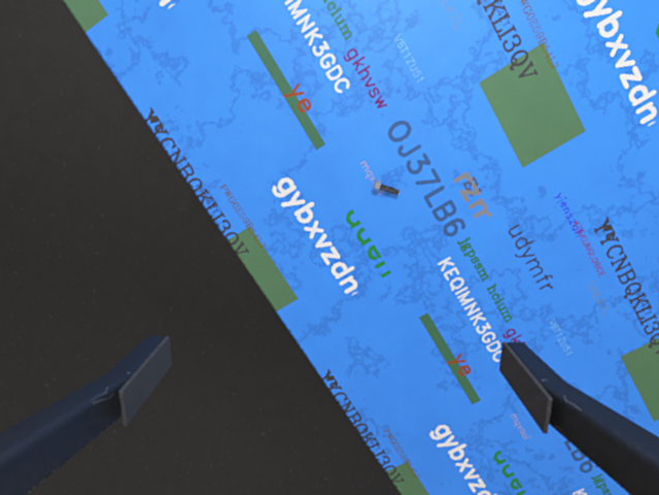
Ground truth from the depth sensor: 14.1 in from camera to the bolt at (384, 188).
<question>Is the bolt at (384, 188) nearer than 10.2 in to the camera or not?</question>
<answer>no</answer>
